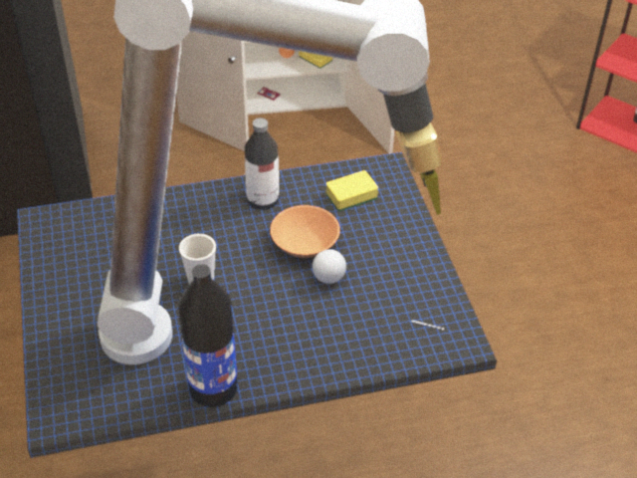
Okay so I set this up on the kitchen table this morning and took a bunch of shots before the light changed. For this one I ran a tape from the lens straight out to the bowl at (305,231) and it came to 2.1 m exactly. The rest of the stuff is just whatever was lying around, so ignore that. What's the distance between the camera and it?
2.1 m.
